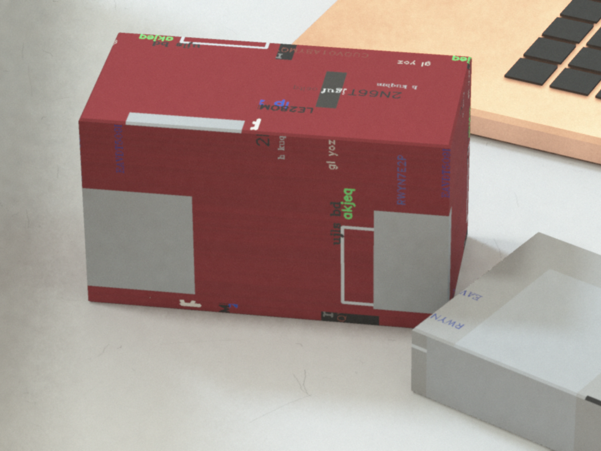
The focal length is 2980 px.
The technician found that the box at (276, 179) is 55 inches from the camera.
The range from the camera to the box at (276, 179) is 55 inches.
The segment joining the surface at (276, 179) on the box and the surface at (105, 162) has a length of 3.2 inches.
